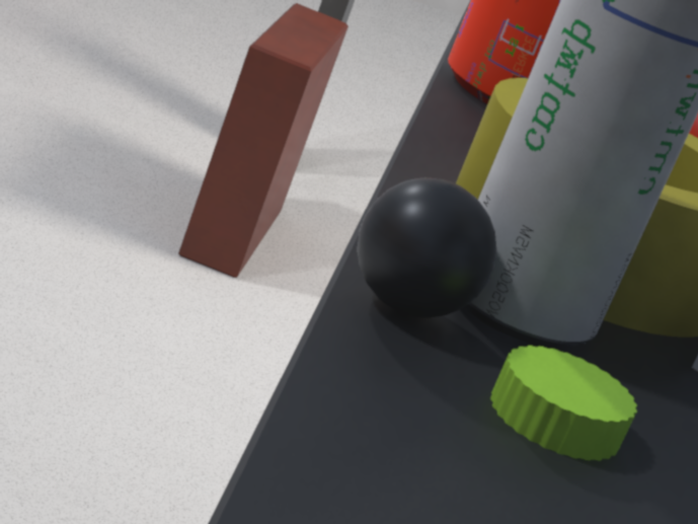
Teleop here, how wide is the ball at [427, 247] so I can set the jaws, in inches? about 1.6 in
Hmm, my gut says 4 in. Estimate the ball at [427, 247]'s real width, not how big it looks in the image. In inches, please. about 1.6 in
